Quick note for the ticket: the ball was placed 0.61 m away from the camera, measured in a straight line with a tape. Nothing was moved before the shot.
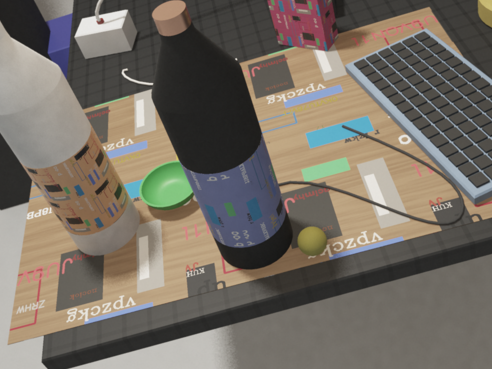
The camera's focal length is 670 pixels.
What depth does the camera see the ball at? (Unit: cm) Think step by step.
Depth ≈ 61.0 cm, as given
Answer: 61.0 cm
